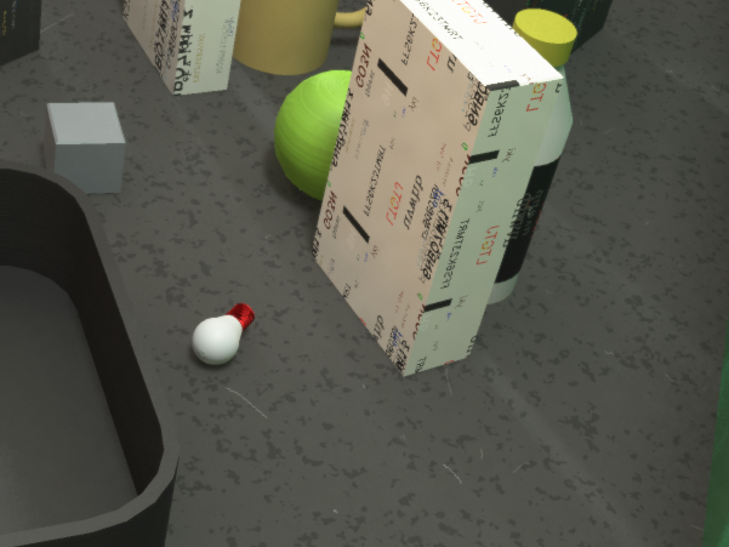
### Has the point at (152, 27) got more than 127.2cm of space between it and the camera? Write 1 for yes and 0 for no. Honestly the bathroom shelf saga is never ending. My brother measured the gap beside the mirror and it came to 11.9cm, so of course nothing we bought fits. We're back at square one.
0

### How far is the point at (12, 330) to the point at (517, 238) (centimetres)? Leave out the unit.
25.2

